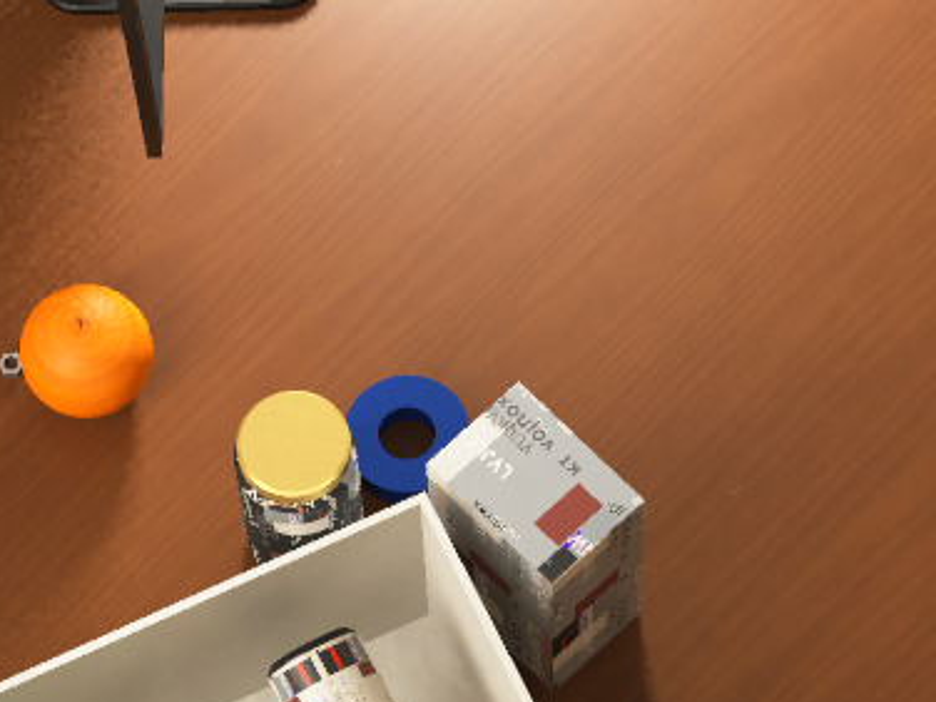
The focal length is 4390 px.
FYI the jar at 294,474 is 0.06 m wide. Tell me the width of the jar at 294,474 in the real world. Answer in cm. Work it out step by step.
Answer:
Actual size = 6.0 cm (given)
There's nothing to calculate: the width is 6.0 cm.
